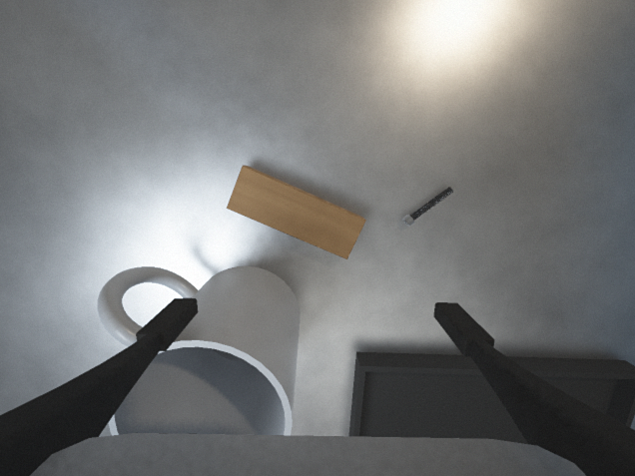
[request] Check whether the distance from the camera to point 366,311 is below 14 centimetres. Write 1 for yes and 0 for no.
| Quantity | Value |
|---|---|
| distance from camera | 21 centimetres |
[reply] 0
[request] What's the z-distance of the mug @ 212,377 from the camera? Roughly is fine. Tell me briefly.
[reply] It's 19 centimetres away.
